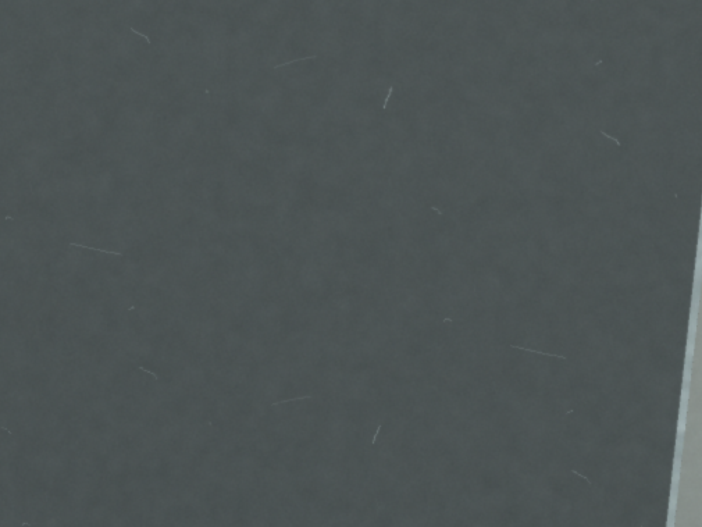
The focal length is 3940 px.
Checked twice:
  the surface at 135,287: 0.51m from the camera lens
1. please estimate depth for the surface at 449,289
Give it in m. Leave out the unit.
0.493
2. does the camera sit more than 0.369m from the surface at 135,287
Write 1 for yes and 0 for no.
1
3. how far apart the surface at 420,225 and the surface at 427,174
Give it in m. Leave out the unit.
0.009
